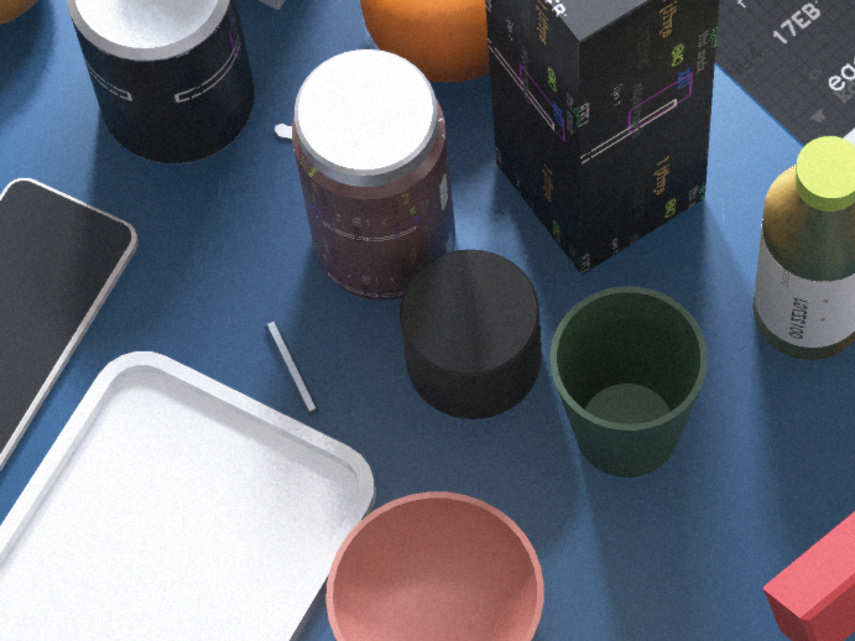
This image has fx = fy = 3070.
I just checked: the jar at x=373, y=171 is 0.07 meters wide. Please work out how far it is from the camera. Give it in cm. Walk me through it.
Actual size = 7.0 cm (as stated)
Endpoints: (301, 189), (448, 160)
Size in pixels = √((448 - 301)² + (189 - 160)²) = 150 px
Distance = focal length · actual size / size in pixels = 3070 · 7.0 / 150 = 143.3 cm
